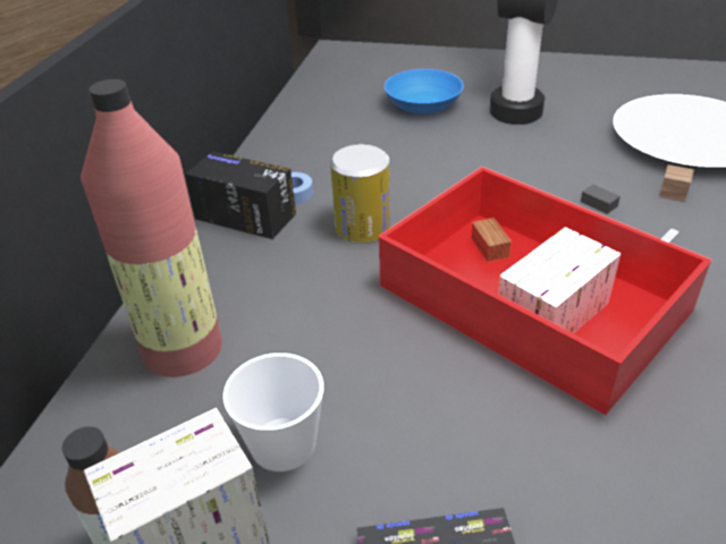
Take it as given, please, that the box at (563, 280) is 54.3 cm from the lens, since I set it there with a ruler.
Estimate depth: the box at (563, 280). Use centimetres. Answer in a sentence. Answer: The range from the camera to the box at (563, 280) is 54.3 cm.
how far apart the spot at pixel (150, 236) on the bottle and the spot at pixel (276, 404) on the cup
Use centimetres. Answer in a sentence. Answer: Between the spot at pixel (150, 236) on the bottle and the spot at pixel (276, 404) on the cup, the distance is 14.9 cm.
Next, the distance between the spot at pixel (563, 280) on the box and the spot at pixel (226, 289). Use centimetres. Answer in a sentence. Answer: The Euclidean distance from the spot at pixel (563, 280) on the box to the spot at pixel (226, 289) measures 29.5 cm.
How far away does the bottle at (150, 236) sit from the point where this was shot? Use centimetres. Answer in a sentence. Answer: The distance from the camera to the bottle at (150, 236) is 47.2 cm.
